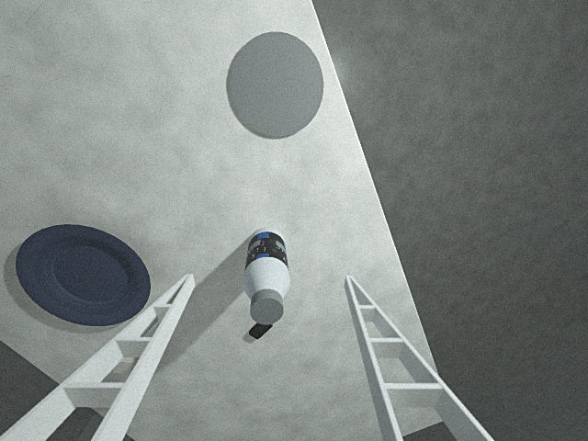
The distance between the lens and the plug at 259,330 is 39.1cm.
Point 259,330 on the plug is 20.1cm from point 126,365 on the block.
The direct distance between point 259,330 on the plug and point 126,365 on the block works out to 20.1cm.
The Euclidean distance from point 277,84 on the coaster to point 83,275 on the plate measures 34.8cm.
